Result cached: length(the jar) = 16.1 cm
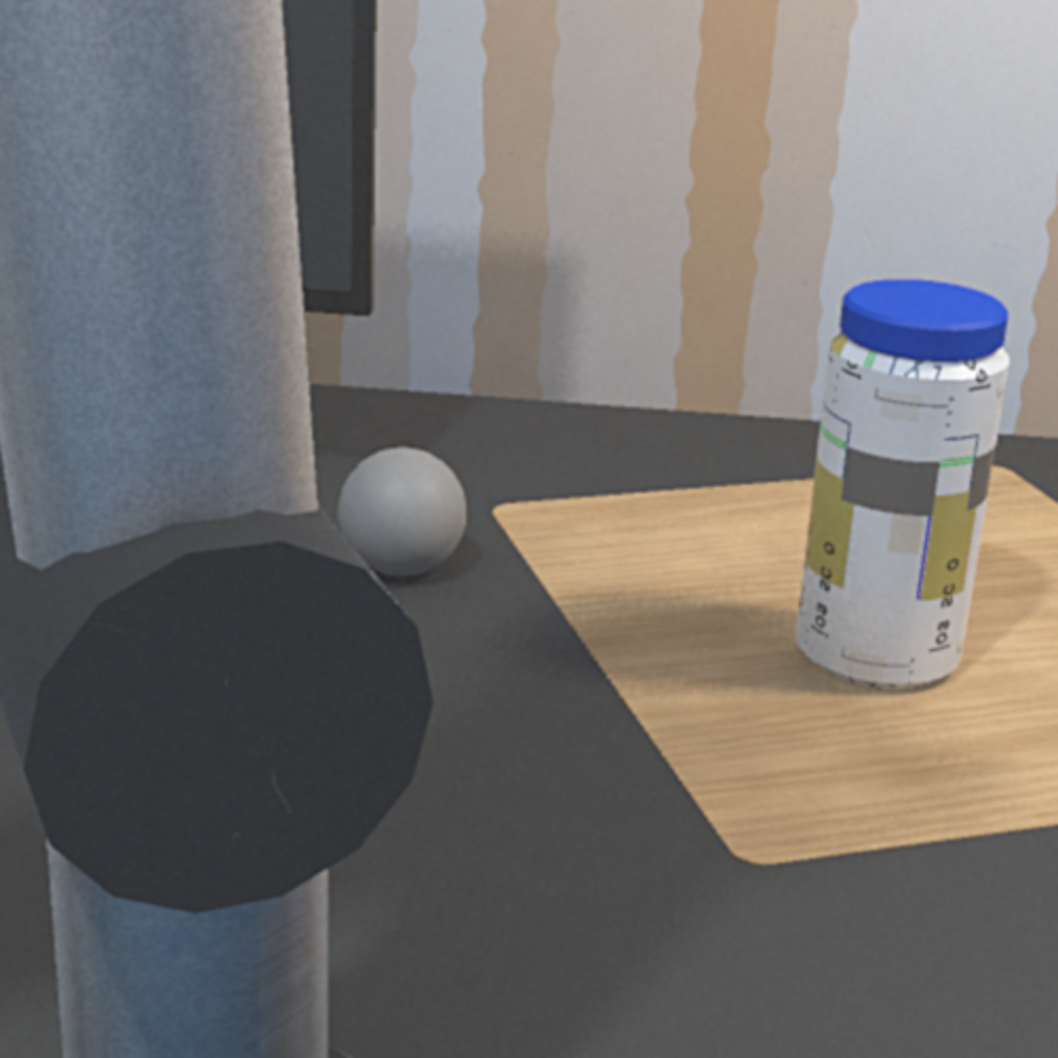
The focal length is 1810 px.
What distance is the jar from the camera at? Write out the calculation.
True size ≈ 16.1 cm, as given
Edges: (868, 686), (930, 280)
Size in the image = √((930 - 868)² + (686 - 280)²) = 411 px
Distance = focal length × true size / size in the image = 1810 × 16.1 / 411 = 70.9 cm
